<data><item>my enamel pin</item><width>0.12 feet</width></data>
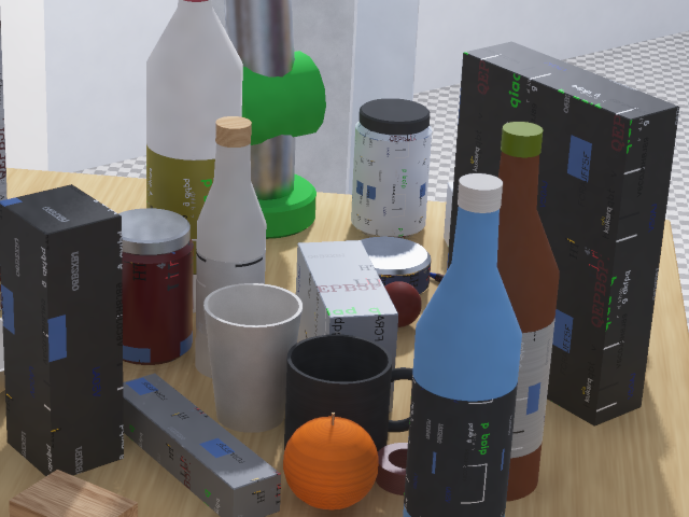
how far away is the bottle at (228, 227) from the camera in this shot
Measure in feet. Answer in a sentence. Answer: Its depth is about 5.1 feet.
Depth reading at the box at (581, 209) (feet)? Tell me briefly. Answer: Maybe 4.9 feet.
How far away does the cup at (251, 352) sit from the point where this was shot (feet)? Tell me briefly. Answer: Maybe 4.8 feet.
